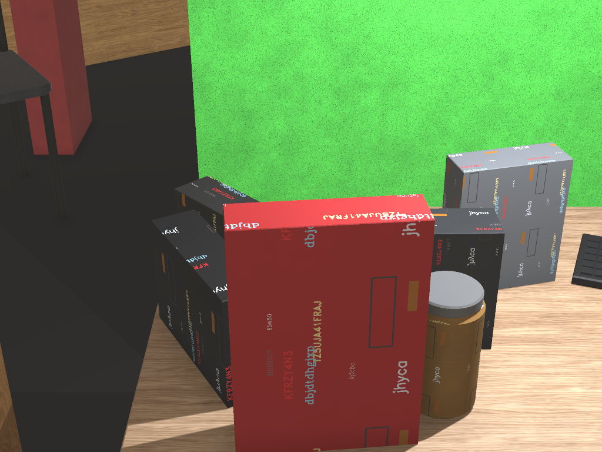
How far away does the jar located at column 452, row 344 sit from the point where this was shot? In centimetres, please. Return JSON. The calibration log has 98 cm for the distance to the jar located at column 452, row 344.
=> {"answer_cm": 98}
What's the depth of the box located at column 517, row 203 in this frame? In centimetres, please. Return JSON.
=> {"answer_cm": 120.7}
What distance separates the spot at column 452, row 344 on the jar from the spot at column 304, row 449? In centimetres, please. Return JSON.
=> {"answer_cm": 19.6}
